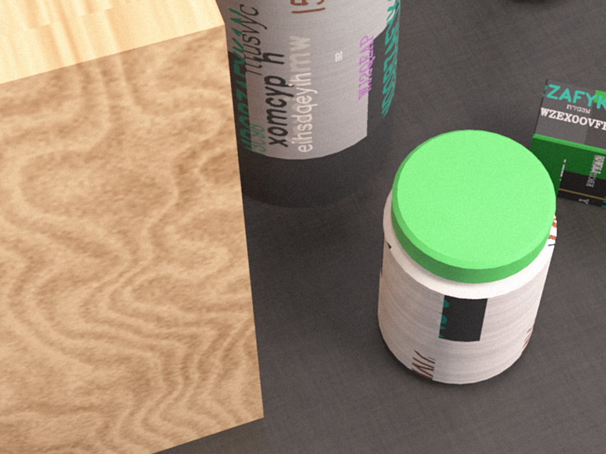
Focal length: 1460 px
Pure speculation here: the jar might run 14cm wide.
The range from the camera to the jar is 54cm.
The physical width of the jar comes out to 6cm.
